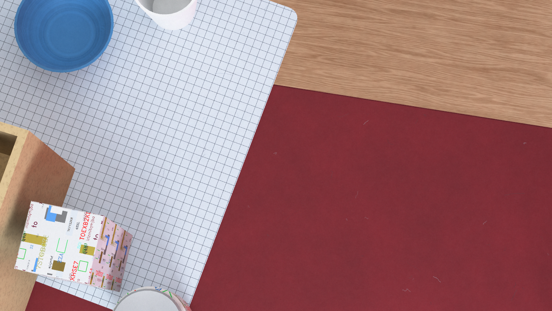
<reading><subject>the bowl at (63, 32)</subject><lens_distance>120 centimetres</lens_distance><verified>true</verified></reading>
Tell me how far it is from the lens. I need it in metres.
1.2 meters
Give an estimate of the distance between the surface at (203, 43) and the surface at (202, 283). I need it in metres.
About 0.297 meters
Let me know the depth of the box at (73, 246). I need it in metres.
About 0.954 meters
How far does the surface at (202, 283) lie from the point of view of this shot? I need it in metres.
About 1.15 meters
